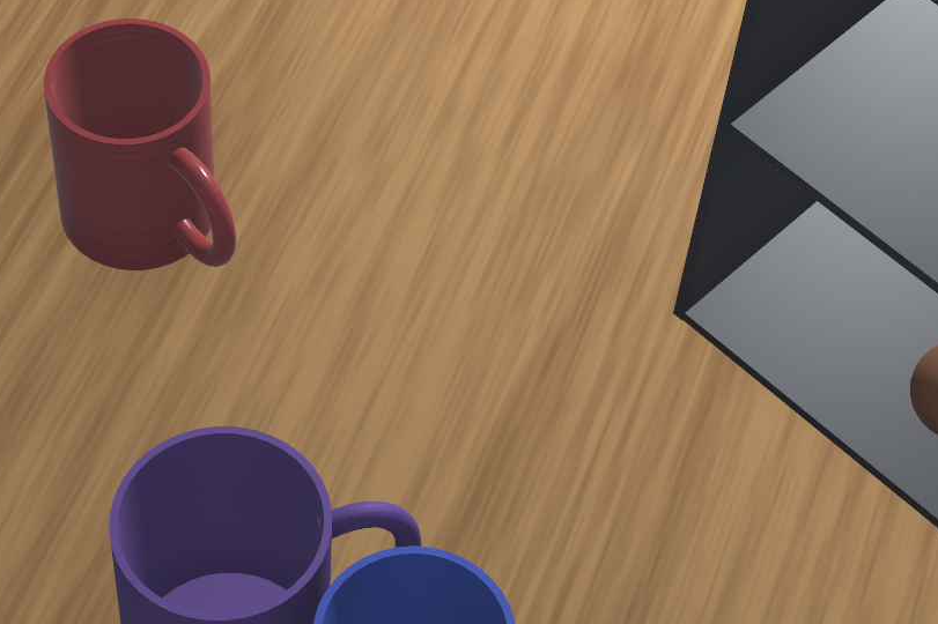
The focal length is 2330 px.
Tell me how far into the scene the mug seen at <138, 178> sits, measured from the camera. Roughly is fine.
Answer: about 97 cm
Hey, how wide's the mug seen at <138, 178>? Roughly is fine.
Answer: about 7 cm
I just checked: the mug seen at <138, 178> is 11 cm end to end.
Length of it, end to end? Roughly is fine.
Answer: 11 cm
